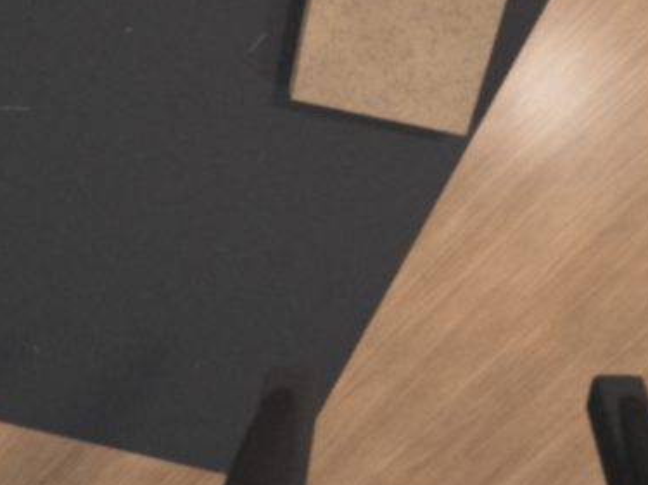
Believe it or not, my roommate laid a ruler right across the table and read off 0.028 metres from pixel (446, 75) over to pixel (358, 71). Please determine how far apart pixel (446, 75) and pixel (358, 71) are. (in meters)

0.028 metres

